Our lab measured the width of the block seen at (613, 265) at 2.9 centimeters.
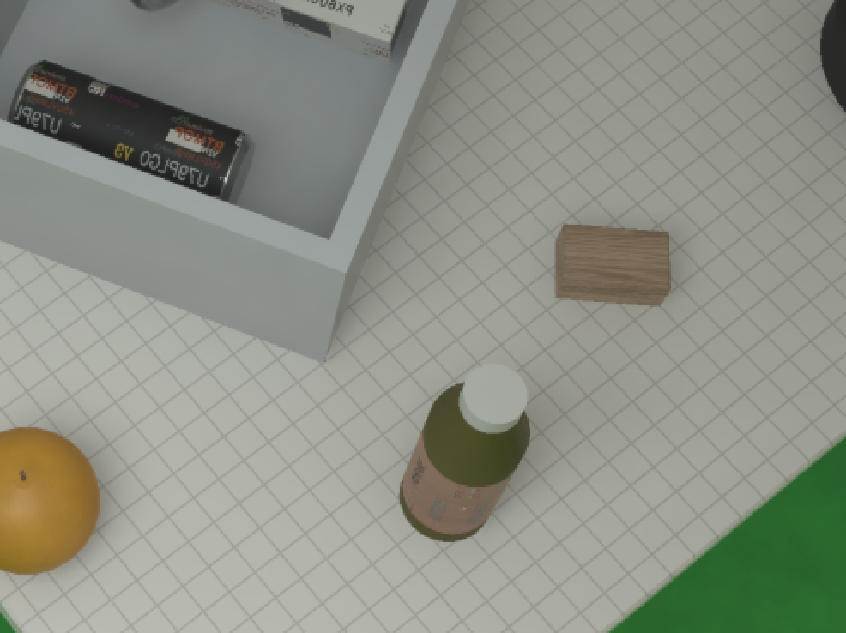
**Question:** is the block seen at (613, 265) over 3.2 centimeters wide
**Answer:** No.

